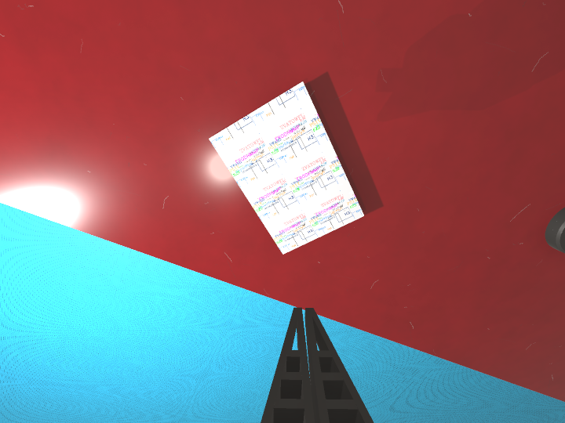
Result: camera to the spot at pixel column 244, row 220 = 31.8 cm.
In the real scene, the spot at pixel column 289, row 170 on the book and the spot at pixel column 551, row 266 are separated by 40.9 cm, point to point.
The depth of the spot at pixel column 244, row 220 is 31.8 cm.
